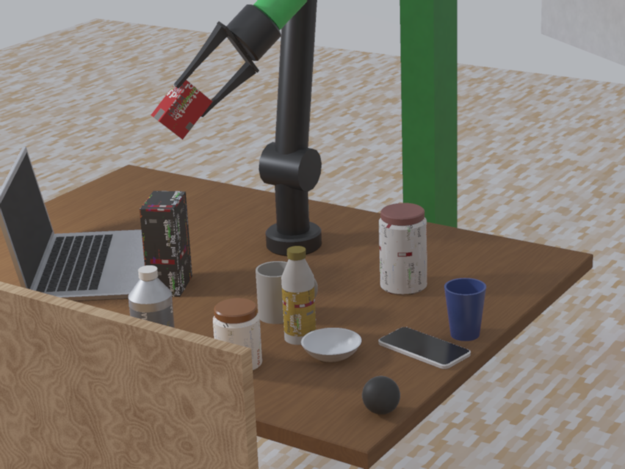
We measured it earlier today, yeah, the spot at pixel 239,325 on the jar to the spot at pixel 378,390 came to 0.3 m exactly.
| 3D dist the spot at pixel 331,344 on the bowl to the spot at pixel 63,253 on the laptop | 0.7 m |
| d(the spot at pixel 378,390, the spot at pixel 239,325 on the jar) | 0.3 m |
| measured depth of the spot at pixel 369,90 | 7.7 m |
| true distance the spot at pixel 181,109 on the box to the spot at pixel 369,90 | 5.2 m |
